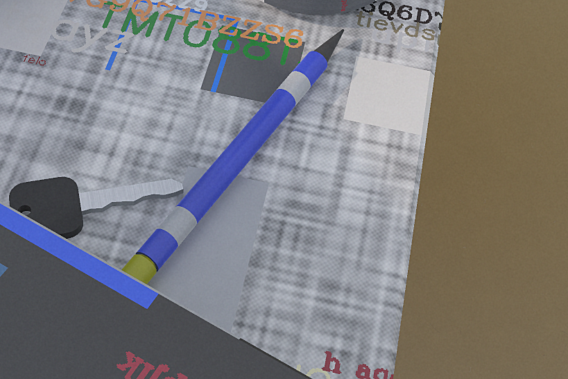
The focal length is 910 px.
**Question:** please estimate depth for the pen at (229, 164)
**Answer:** Approximately 29.4 cm.

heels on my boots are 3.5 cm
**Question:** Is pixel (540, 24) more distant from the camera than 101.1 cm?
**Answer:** Yes.

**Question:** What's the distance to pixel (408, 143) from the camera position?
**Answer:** Approximately 31.6 cm.

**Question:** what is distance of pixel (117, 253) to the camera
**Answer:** Approximately 28.2 cm.

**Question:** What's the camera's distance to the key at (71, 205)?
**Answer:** Approximately 28.6 cm.

